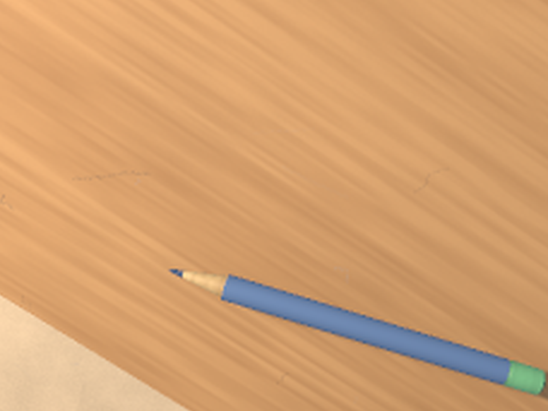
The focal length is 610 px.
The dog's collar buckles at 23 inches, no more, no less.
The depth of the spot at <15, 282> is 8.6 inches.
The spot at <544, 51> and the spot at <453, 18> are 1.2 inches apart.
